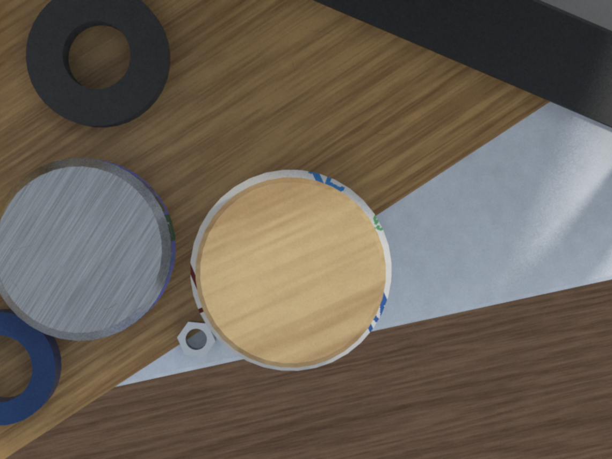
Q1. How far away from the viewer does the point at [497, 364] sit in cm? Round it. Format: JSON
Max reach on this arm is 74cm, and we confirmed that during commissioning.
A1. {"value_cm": 140}

